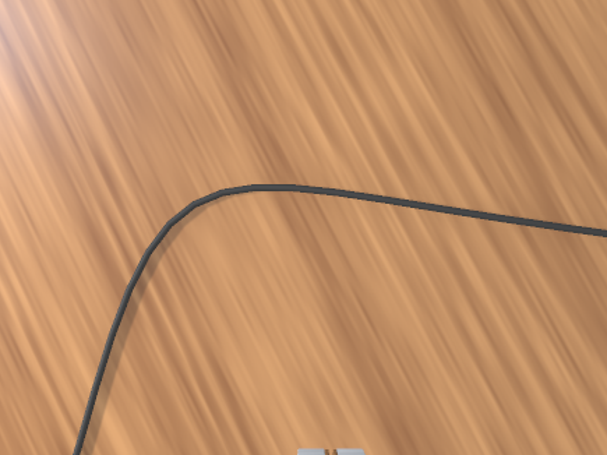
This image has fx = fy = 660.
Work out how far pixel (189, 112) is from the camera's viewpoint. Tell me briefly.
11 inches or so.
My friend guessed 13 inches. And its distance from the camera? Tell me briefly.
I'd estimate 11 inches.
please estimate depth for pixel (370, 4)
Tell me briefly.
It's 11 inches away.
